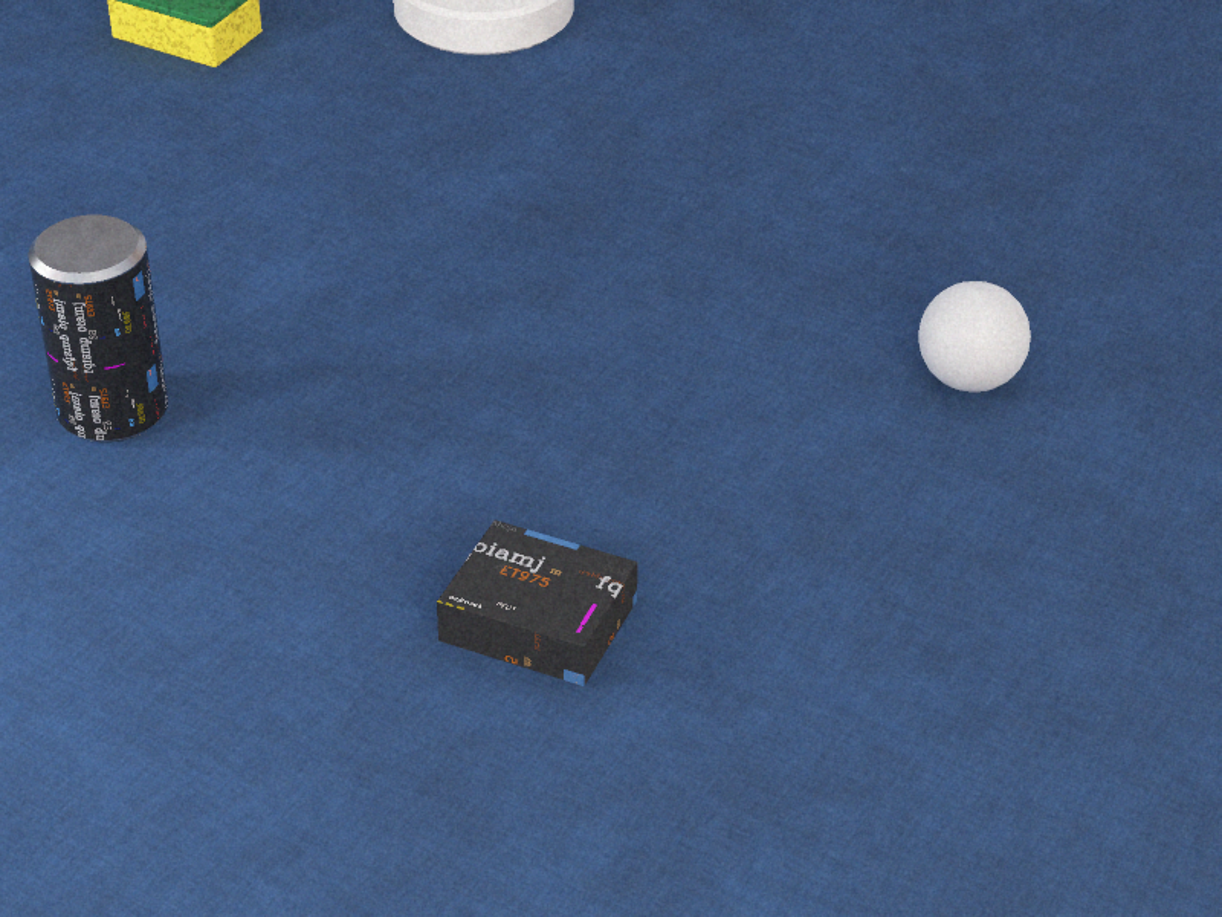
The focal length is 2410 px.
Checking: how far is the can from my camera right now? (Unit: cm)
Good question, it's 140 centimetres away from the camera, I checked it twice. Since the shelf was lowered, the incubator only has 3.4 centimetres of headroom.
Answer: 140 centimetres
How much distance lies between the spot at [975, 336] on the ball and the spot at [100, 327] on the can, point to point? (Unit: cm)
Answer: ~52 centimetres
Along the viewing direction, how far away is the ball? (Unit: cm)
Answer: ~146 centimetres
